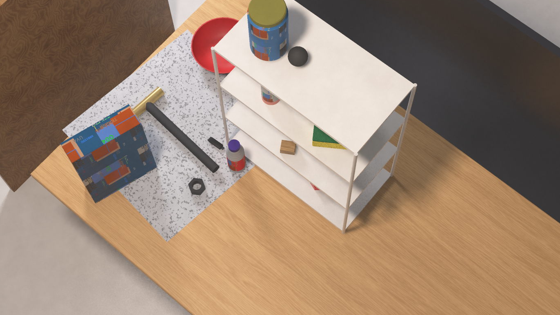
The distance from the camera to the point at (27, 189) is 3.2 meters.
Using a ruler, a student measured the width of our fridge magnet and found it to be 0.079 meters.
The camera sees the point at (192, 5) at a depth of 3.5 meters.
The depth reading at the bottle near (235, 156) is 2.4 meters.
